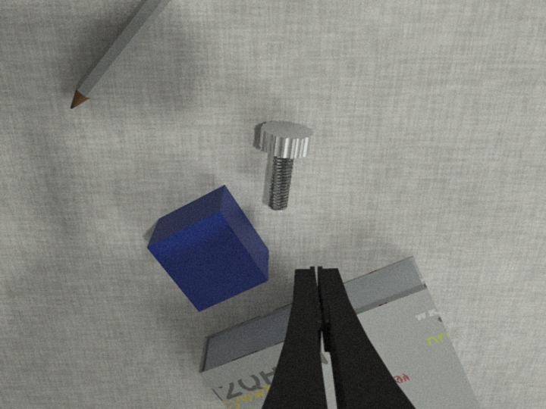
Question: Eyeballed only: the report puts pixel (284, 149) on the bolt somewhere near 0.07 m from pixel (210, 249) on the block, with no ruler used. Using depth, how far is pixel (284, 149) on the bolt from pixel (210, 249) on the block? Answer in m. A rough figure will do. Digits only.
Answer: 0.06

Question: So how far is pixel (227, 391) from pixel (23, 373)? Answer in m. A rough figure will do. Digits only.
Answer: 0.14

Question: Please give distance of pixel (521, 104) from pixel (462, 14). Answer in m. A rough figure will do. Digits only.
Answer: 0.05

